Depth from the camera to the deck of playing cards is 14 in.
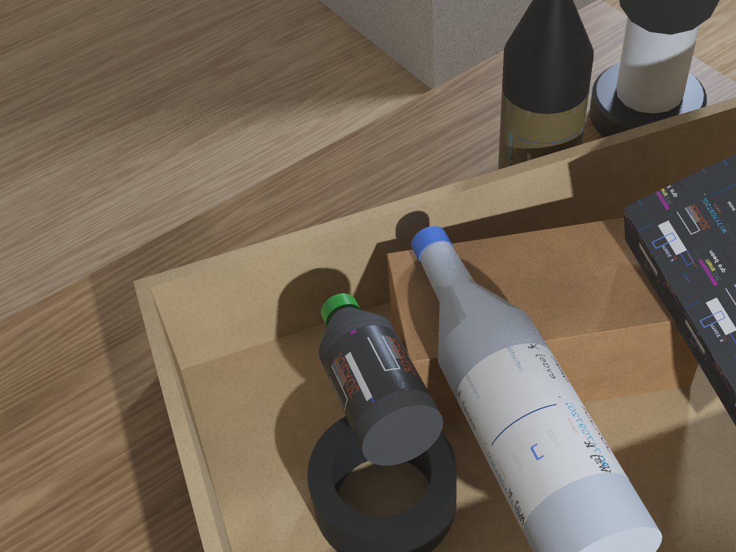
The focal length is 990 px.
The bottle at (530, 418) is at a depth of 25.4 in.
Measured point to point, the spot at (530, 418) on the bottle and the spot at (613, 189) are 13.2 in apart.
